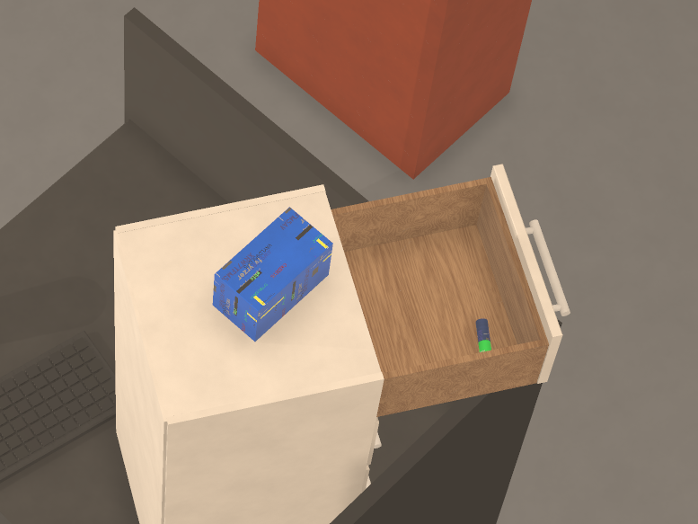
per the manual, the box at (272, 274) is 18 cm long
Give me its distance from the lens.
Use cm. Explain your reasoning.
Physical span ≈ 18.0 cm, as given
Edge pixels: (225, 316), (318, 231)
Span in pixels = √((318 - 225)² + (316 - 231)²) = 126 px
Focal length ≈ 2510 px
Distance from the camera = focal length · physical span / span in pixels = 2510 · 18.0 / 126 = 358.6 cm
